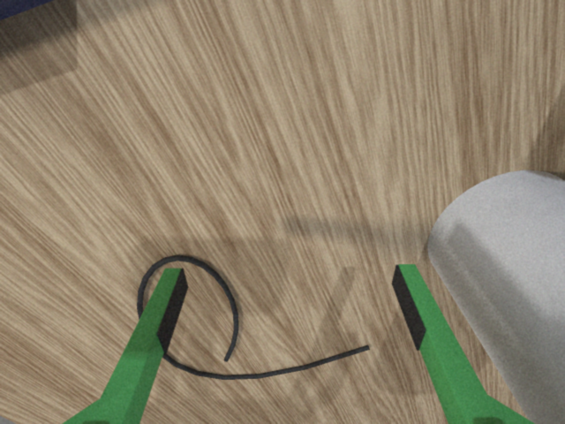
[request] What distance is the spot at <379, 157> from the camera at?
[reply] 14.1 cm.
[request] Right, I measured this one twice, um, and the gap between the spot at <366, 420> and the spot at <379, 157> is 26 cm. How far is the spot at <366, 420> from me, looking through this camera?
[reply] 29 cm.
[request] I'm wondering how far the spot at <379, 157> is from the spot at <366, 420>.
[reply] 26 cm.
